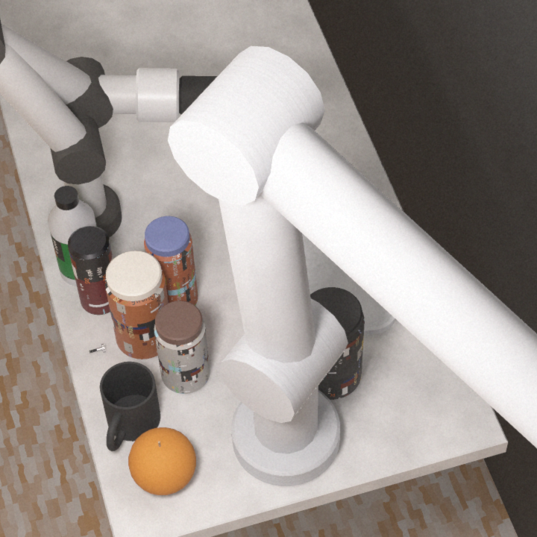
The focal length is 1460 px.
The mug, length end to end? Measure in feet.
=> roughly 0.3 feet
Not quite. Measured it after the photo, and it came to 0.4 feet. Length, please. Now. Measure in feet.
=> 0.4 feet
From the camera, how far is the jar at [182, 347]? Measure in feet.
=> roughly 7.1 feet
